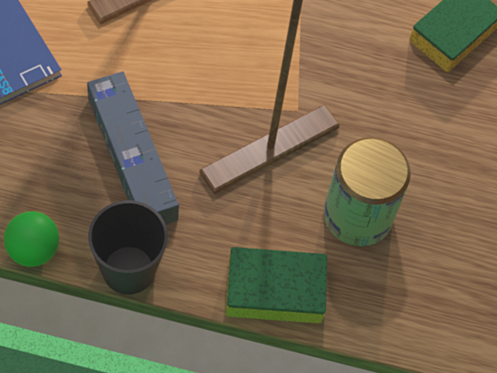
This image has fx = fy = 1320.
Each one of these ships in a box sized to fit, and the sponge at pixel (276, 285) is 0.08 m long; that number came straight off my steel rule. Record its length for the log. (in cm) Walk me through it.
Physical size ≈ 8.0 cm (given)
Answer: 8.0 cm
